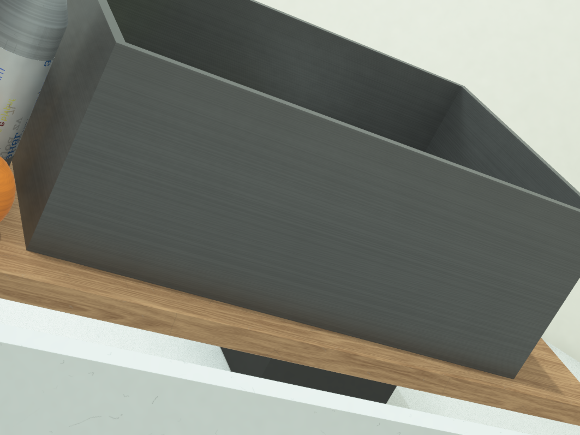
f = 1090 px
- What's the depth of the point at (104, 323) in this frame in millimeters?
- 2816 millimeters
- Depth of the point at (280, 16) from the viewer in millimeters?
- 1404 millimeters
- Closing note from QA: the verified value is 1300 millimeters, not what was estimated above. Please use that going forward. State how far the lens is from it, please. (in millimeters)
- 1300 millimeters
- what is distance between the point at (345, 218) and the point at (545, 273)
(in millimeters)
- 244 millimeters
